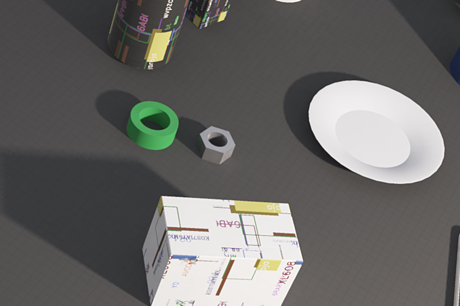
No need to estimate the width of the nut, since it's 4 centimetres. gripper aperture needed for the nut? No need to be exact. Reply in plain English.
4 centimetres

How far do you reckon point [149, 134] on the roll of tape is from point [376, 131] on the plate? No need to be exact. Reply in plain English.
I get 29 centimetres.

